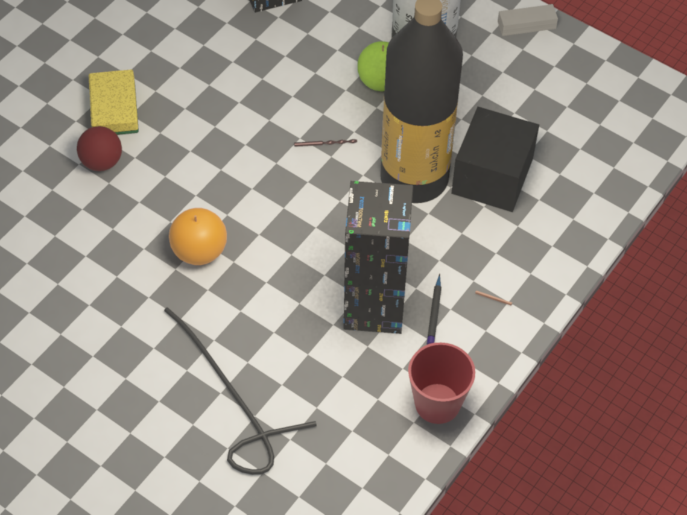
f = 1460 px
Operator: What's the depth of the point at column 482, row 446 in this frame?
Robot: Approximately 2.54 m
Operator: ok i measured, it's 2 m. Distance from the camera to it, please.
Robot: 2 m
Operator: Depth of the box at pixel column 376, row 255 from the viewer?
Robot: Approximately 1.26 m
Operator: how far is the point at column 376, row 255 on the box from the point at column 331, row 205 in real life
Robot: Approximately 0.2 m
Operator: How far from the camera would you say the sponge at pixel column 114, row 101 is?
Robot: Approximately 1.49 m
